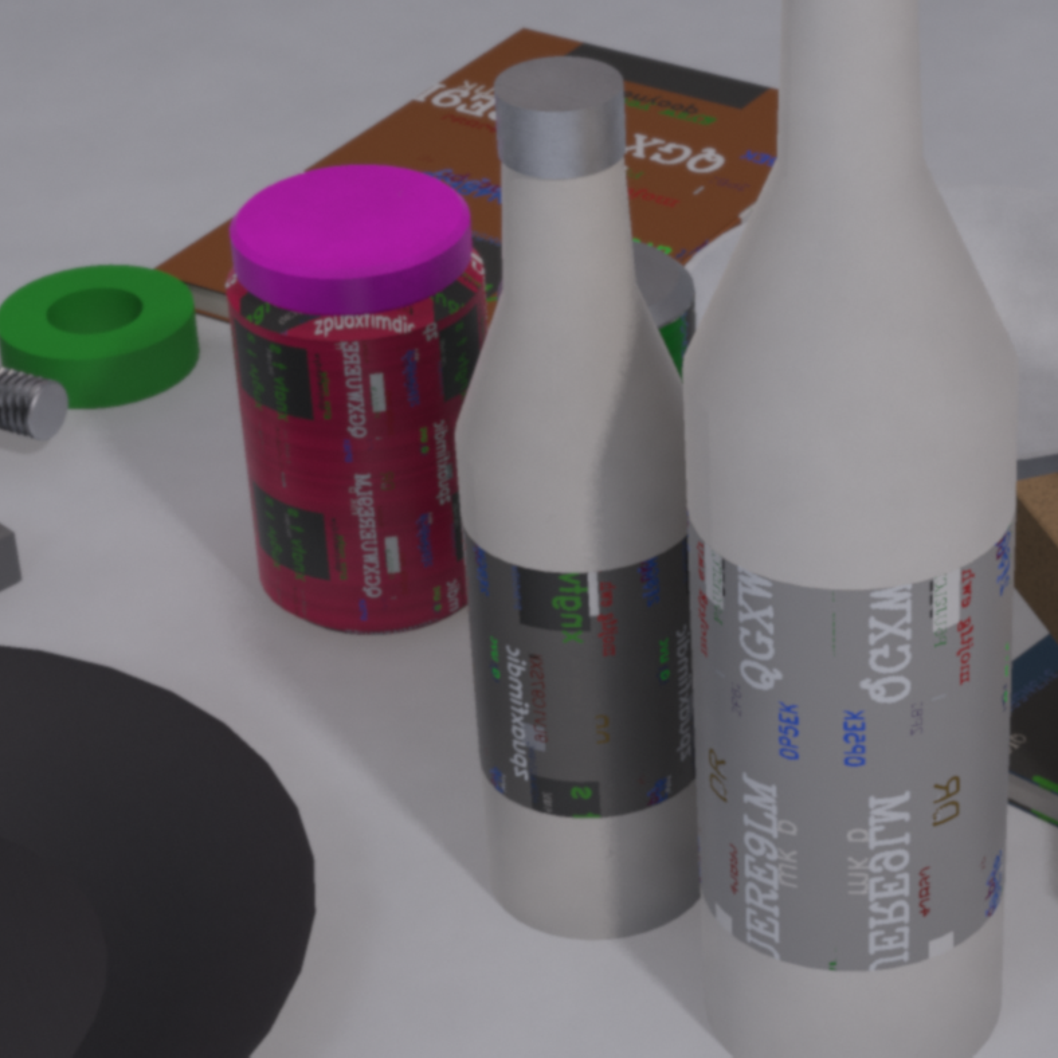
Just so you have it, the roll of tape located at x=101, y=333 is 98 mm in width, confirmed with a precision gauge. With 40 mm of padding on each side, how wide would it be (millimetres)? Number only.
178
